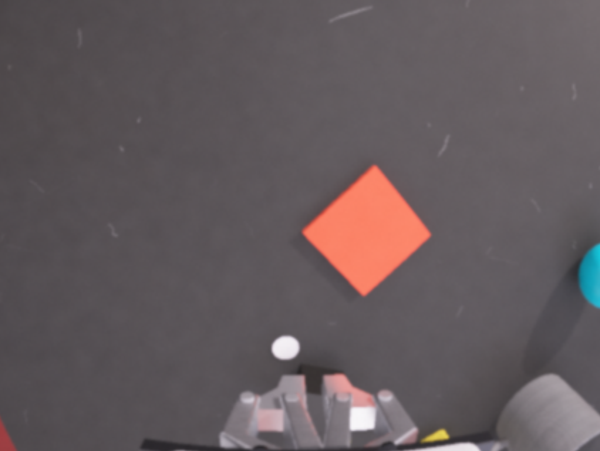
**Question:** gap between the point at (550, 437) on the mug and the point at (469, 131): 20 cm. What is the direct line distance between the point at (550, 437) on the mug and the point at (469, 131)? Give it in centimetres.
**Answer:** 20 cm

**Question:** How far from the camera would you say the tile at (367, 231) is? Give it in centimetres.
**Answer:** 17 cm

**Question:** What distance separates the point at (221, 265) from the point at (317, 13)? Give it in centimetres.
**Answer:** 12.7 cm

